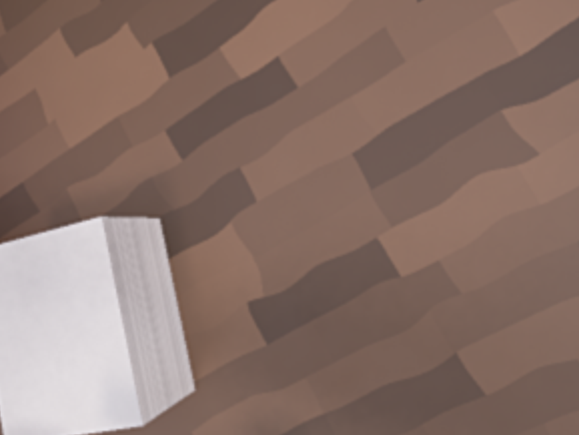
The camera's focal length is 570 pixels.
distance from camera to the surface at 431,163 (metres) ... 0.164
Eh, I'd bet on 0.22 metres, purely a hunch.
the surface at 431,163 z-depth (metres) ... 0.164
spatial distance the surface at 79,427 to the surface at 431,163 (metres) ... 0.121
